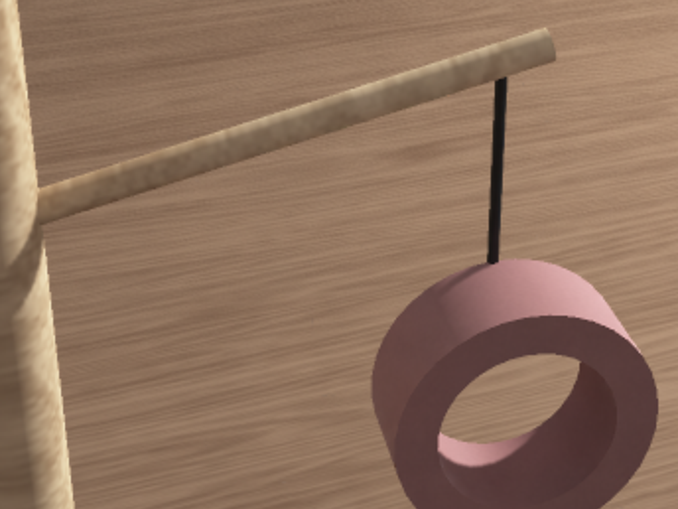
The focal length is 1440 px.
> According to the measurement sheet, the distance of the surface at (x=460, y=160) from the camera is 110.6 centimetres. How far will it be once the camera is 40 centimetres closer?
70.6 centimetres
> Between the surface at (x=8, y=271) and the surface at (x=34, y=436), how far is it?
4.1 centimetres
